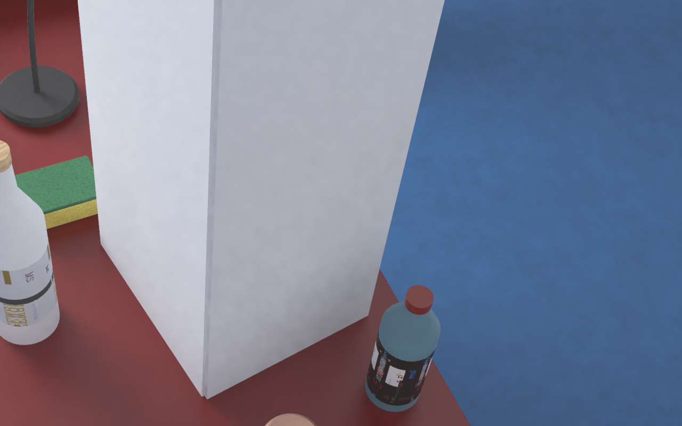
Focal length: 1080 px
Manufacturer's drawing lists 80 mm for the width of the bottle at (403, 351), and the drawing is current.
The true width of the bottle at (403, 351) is 80 mm.
